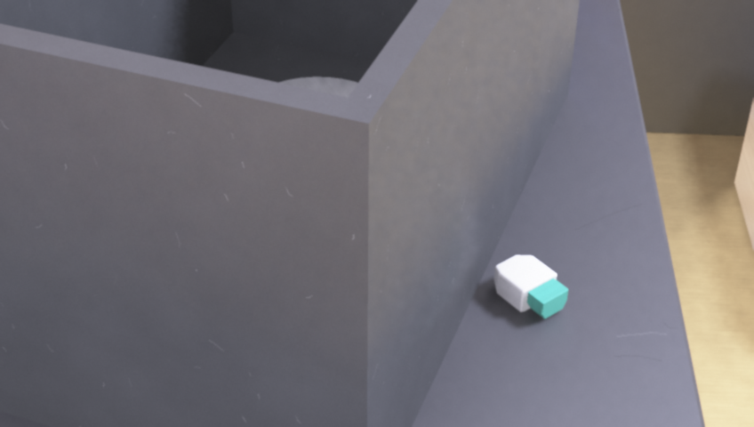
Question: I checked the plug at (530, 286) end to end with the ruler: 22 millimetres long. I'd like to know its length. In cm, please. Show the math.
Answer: Physical span ≈ 2.2 cm (as stated)
So the length is 2.2 cm.
